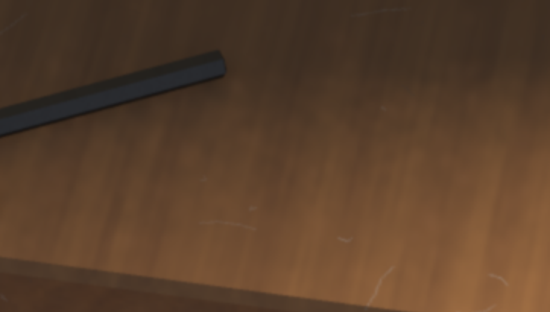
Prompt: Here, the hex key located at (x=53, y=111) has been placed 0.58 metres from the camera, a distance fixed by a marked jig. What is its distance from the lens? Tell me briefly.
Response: Using the given value, 0.58 metres.

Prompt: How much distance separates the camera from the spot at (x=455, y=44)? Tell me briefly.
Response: The camera is 0.594 metres from the spot at (x=455, y=44).

